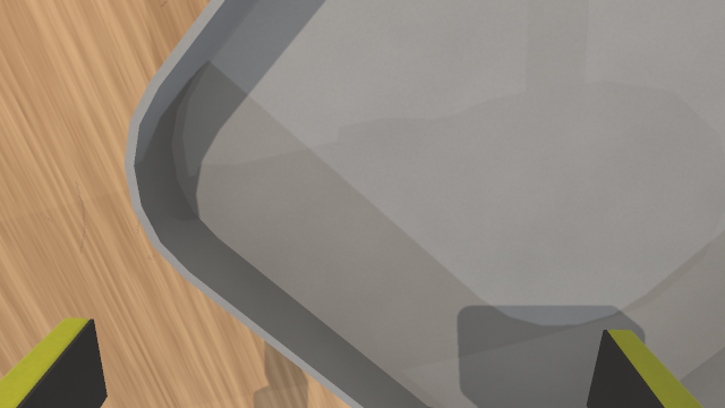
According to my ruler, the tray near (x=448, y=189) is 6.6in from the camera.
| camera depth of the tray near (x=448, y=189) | 6.6in |
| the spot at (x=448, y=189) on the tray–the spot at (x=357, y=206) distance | 1.1in |
